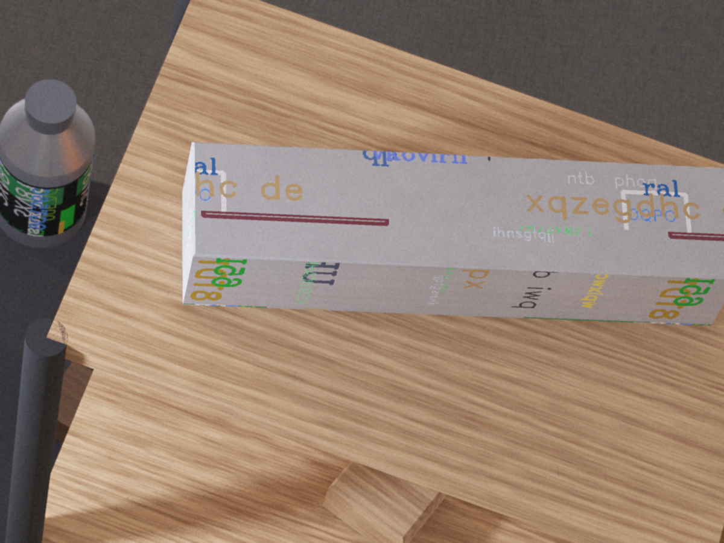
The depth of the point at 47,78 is 265.4 cm.
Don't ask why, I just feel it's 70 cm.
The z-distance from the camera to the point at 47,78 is 265.4 cm.
